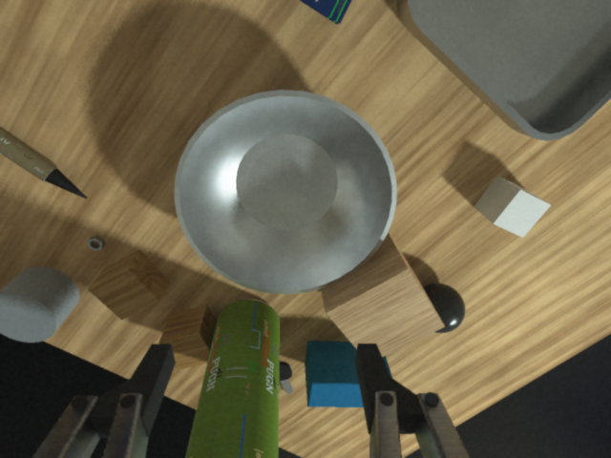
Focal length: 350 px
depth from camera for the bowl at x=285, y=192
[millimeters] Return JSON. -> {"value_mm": 243}
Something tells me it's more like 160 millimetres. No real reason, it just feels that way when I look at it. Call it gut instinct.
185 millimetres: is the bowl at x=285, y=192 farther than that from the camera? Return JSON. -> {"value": true}
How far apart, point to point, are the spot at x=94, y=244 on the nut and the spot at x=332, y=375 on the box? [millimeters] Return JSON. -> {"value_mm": 212}
